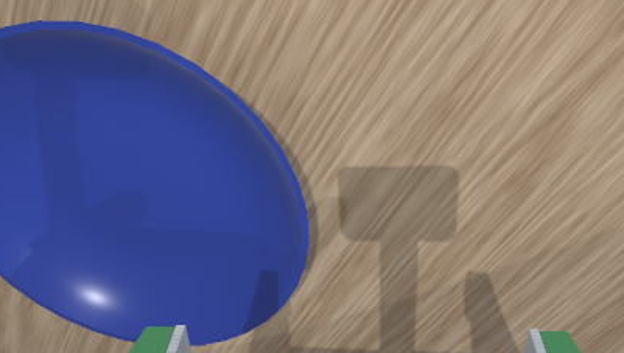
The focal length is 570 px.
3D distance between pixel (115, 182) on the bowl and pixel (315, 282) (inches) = 4.2
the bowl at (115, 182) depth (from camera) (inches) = 10.9
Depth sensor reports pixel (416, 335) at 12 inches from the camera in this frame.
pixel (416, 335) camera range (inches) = 12
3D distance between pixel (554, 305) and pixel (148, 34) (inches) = 8.9
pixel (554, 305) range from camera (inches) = 10.9
